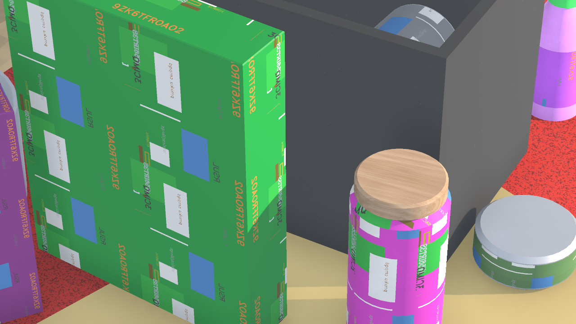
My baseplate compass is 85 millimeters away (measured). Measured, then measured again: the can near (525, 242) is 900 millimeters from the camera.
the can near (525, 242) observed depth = 900 millimeters
